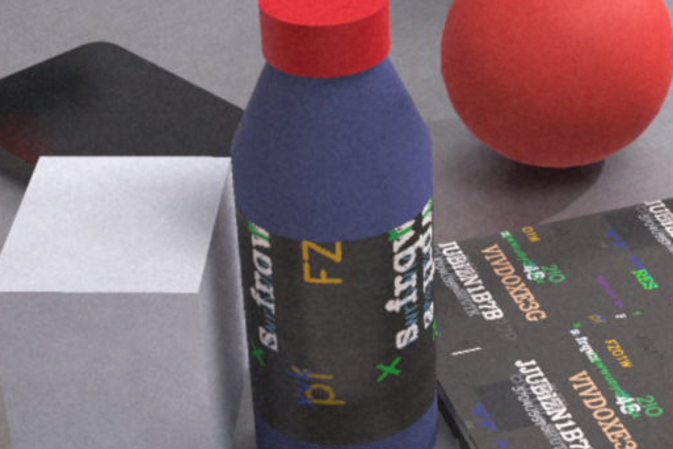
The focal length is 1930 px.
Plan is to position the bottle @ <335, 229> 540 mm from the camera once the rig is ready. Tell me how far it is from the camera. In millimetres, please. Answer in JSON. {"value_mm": 448}
